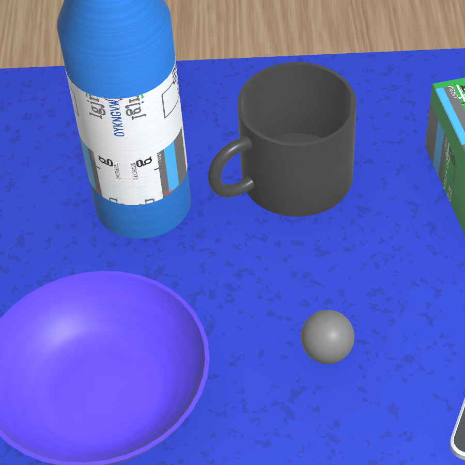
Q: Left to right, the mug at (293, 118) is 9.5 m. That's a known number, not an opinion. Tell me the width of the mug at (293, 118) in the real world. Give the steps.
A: 9.5 m can't be right, so I'll go by the picture.
Depth ≈ 89.2 cm
Edge pixels: (238, 120), (353, 157)
Size in pixels = √((353 − 238)² + (157 − 120)²) = 121 px
Focal length ≈ 1170 px
Actual size = depth × size in pixels ÷ focal length = 89.2 × 121 ÷ 1170 = 9.2 cm
